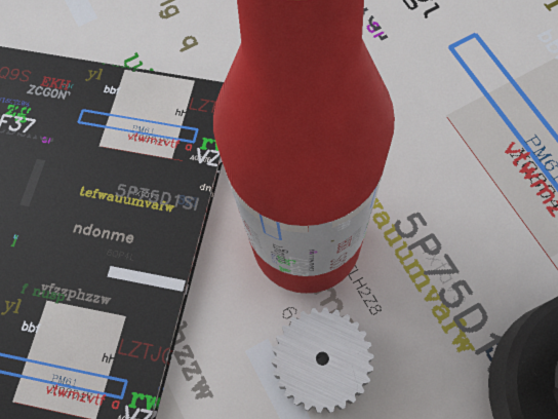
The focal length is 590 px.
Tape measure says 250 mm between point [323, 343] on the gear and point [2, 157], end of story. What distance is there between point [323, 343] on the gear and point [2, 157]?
250 mm

